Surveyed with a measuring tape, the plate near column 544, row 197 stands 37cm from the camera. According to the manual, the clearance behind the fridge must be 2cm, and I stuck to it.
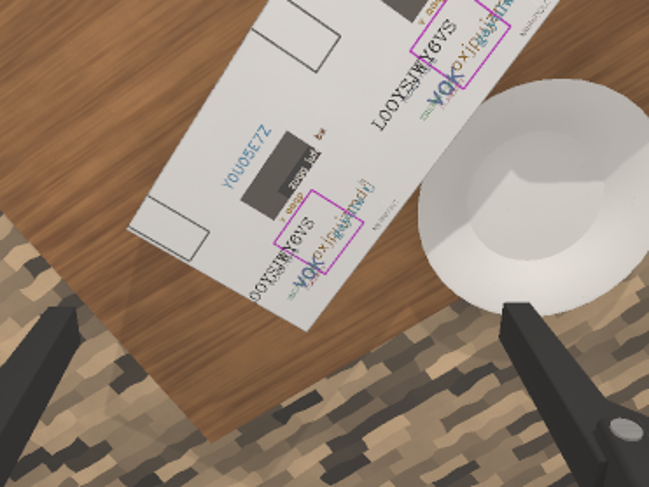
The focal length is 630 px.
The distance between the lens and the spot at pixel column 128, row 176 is 35cm.
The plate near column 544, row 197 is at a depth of 37cm.
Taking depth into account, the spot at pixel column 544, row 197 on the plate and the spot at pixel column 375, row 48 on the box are 15cm apart.
